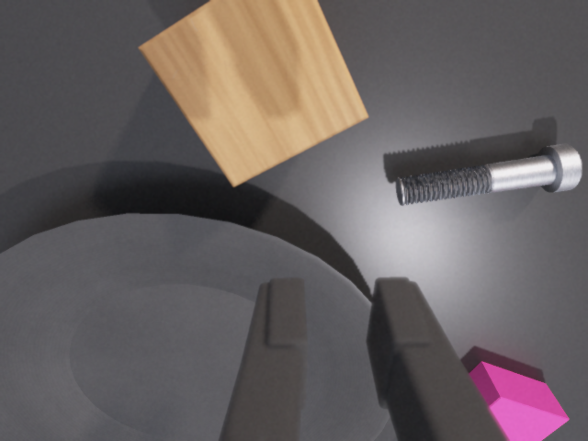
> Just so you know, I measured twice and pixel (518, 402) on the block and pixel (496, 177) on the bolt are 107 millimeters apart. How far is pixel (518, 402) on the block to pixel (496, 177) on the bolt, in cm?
10.7 centimeters.
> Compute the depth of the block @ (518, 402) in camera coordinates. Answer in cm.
17 centimeters.
